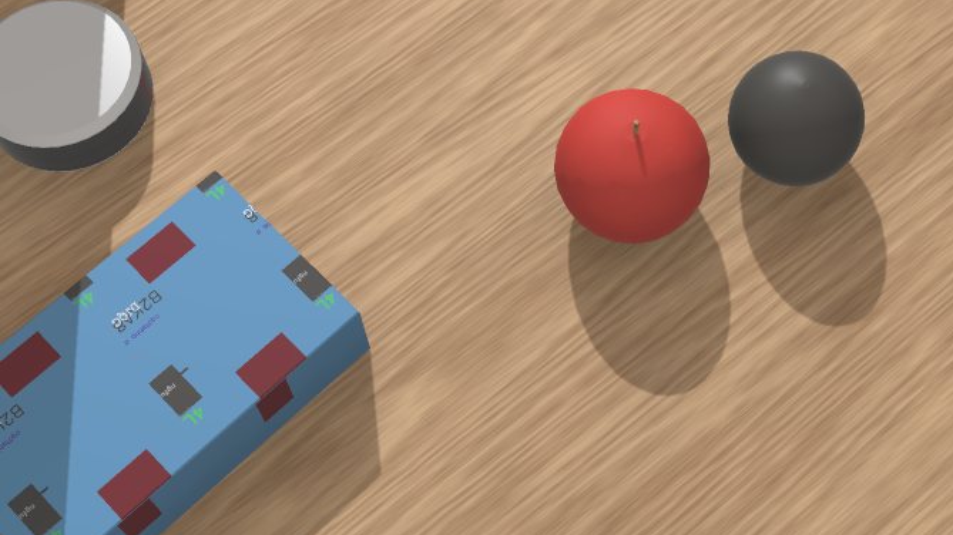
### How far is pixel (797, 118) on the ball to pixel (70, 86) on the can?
14 inches

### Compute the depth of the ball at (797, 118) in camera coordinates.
29.5 inches

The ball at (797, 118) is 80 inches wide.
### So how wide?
About 2.5 inches, going by the photo. Is 80 inches a typo?

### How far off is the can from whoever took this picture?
30.8 inches

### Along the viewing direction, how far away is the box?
27.9 inches

